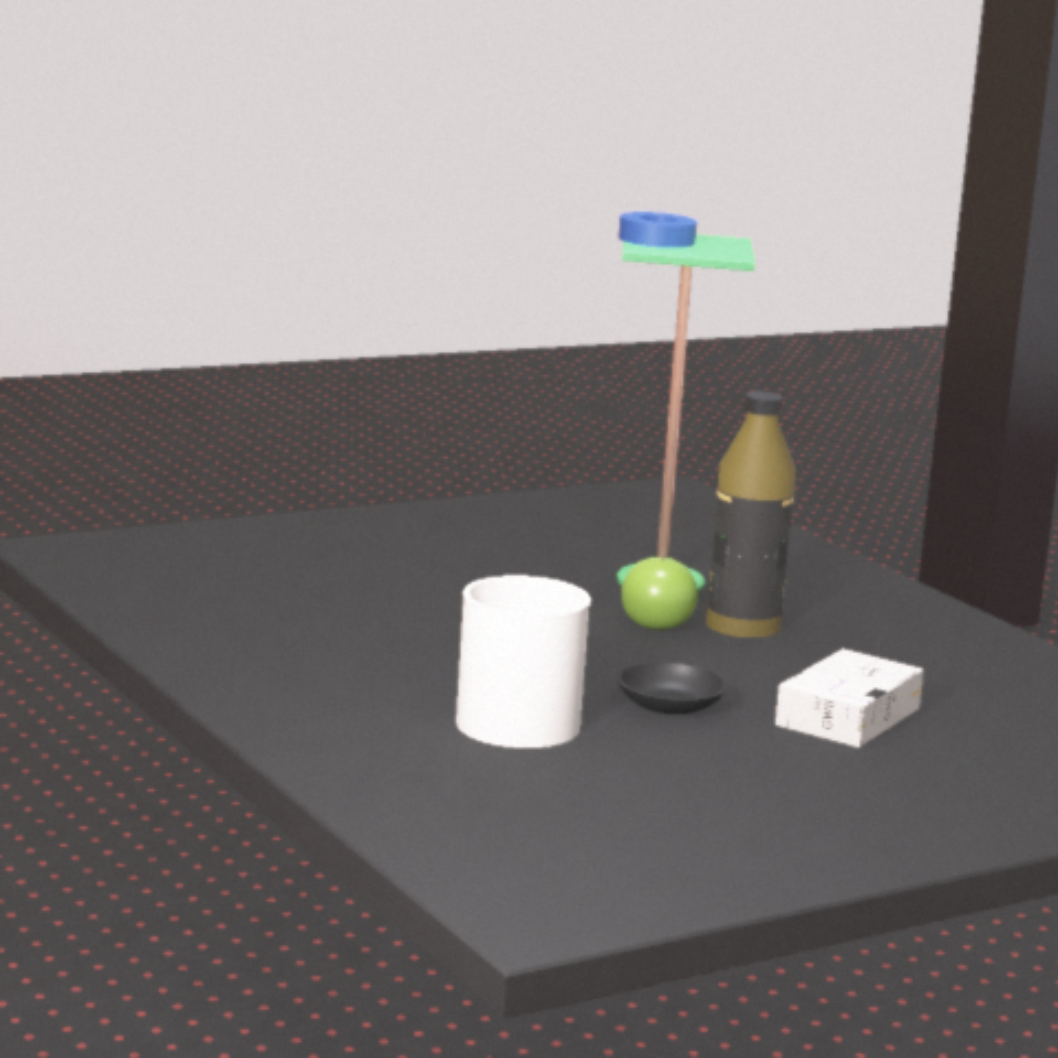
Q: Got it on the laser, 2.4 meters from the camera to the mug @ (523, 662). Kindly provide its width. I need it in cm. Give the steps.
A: Depth = 240.0 cm (as stated)
Opposite edges: (462, 658), (583, 665)
Span in the image = √((583 − 462)² + (665 − 658)²) = 121 px
Focal length ≈ 2530 px
Real span = depth × span in the image ÷ focal length = 240.0 × 121 ÷ 2530 = 11.5 cm
